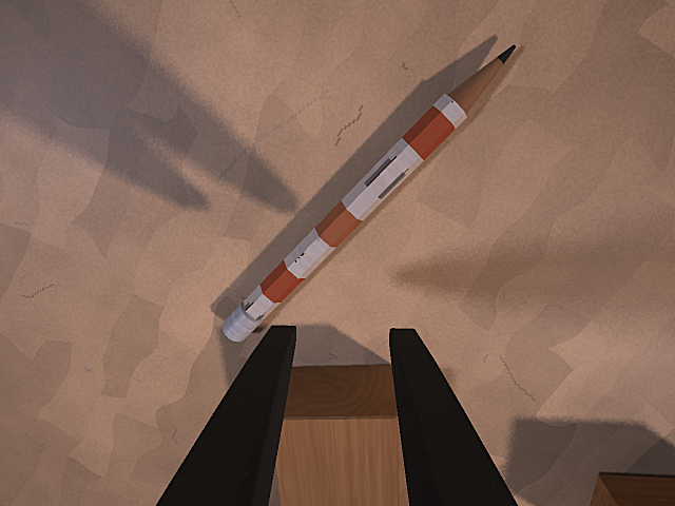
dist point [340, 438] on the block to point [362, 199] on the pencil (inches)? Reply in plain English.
Approximately 2.7 inches.

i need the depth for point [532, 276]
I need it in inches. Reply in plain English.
I'd estimate 5.2 inches.

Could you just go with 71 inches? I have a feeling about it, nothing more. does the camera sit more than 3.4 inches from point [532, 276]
Yes.

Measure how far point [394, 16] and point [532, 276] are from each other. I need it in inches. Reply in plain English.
My estimate is 3.3 inches.

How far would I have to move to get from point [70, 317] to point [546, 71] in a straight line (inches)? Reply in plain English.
Roughly 6.4 inches.

